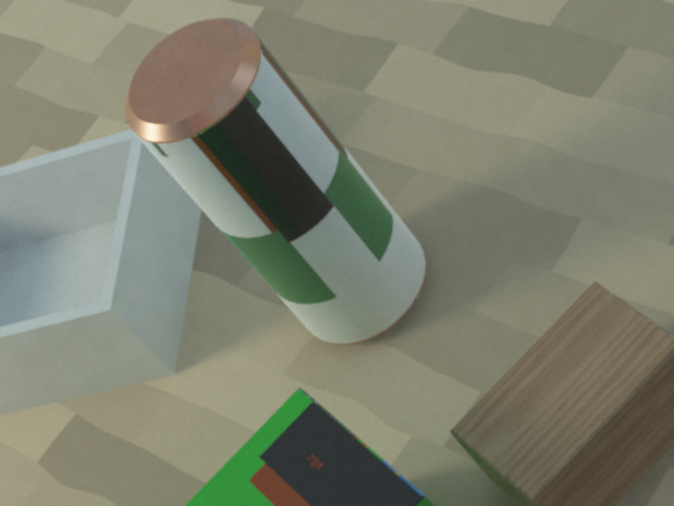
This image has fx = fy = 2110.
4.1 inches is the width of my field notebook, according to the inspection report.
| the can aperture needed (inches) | 2 |
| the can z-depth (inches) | 28.2 |
